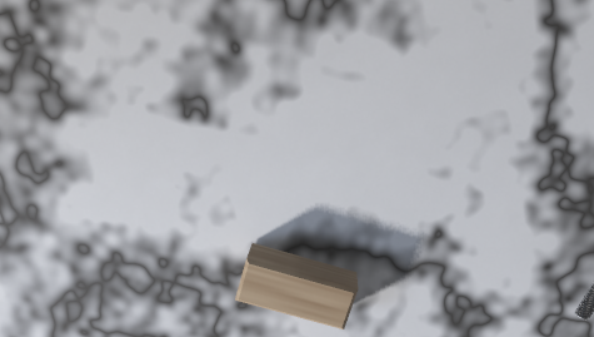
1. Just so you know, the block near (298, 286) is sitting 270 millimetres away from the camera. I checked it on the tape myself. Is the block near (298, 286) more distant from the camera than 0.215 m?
yes
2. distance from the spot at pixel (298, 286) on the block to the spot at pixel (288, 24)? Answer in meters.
0.115 m
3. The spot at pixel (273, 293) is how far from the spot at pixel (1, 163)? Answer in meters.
0.139 m
